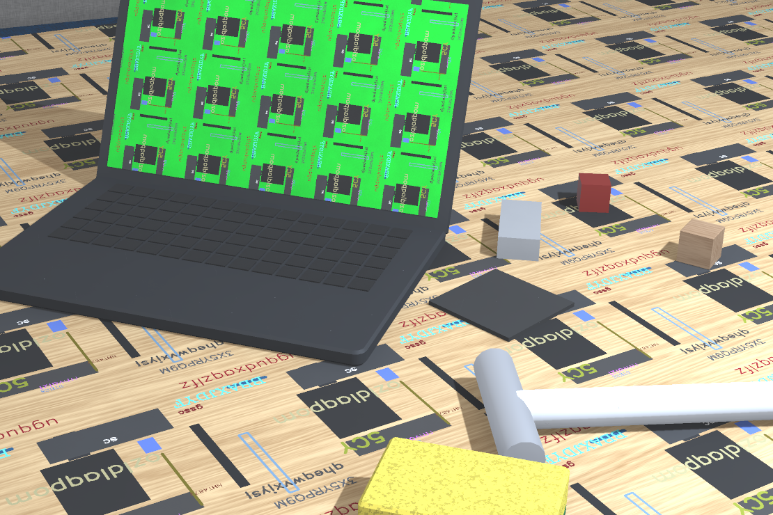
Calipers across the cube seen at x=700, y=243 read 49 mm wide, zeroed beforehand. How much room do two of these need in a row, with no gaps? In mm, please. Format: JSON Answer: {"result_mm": 98}
